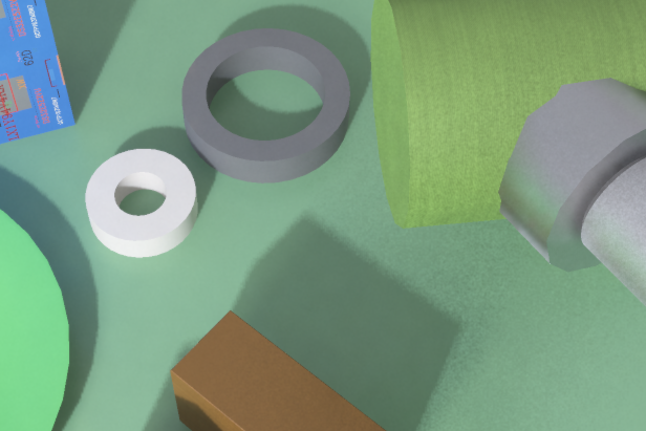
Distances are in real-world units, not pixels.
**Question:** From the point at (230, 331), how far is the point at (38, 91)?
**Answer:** 0.219 meters

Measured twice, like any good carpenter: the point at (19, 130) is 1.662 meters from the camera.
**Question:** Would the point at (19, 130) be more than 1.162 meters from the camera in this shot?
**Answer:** Yes

